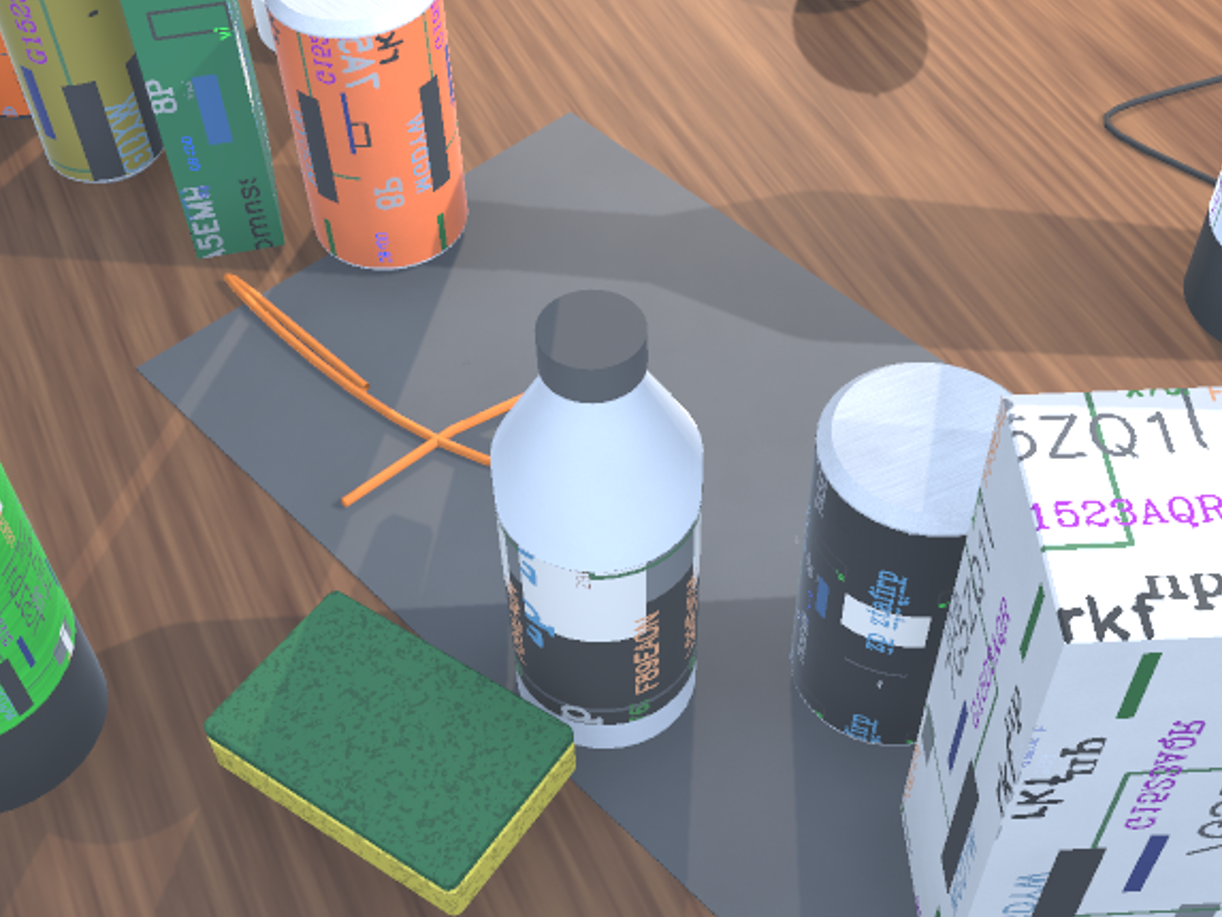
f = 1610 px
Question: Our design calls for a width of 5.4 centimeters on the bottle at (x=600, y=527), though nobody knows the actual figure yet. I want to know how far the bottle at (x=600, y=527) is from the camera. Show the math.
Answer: Real size ≈ 5.9 cm
Endpoints: (497, 519), (700, 519)
Size in the image = 700 − 497 = 203 px
Distance = focal length × real size / size in the image = 1610 × 5.9 / 203 = 46.8 cm
